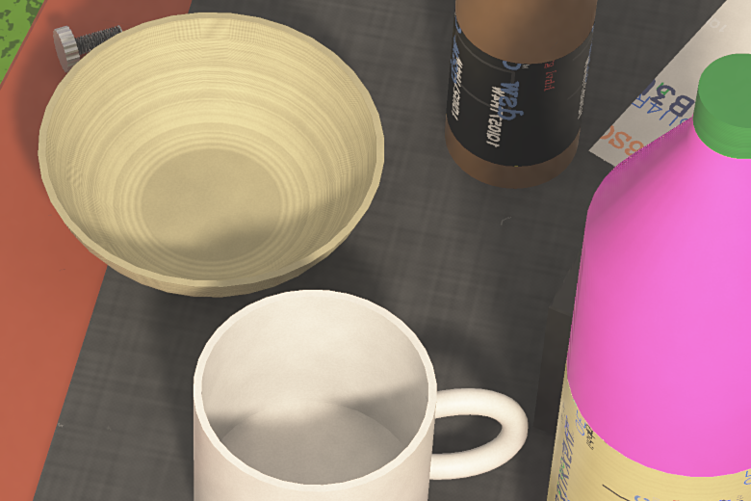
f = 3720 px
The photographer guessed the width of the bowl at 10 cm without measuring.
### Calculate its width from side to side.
14 cm

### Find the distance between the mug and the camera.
146 cm

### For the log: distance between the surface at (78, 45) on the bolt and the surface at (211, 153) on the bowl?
8 cm

